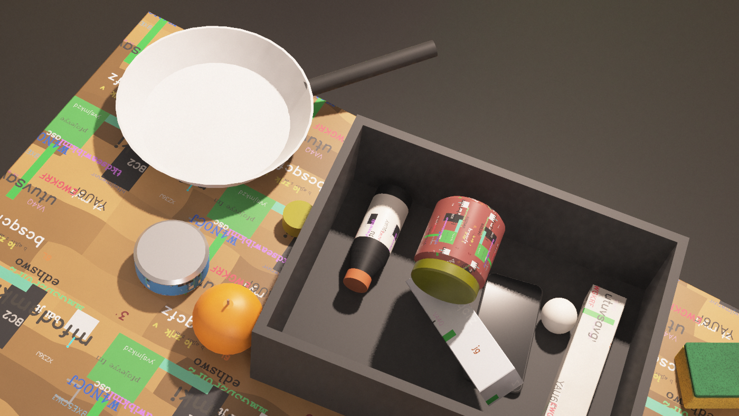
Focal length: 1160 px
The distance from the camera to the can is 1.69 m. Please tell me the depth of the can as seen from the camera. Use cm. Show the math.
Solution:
Distance from the camera = 169.0 cm (your figure)
No estimate is needed, so the answer is 169.0 cm.
